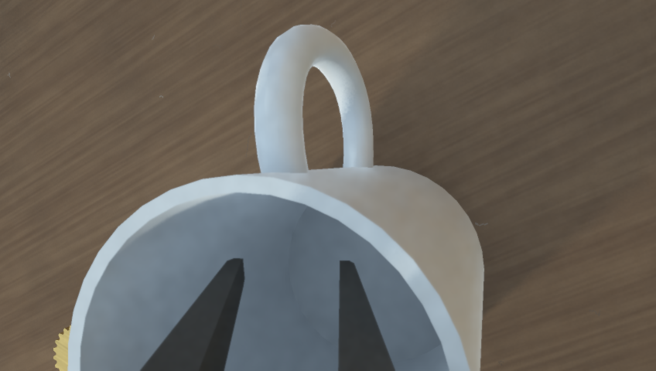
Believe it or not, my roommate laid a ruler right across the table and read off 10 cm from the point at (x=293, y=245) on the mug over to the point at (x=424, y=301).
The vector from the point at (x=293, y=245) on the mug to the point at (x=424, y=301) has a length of 10 cm.
